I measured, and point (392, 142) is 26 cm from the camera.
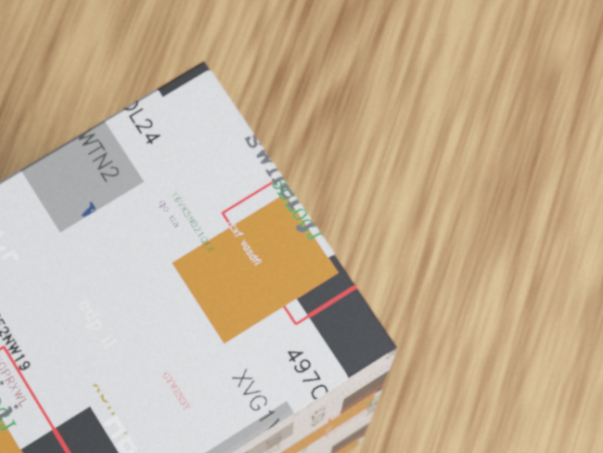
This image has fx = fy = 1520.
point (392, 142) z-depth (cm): 26
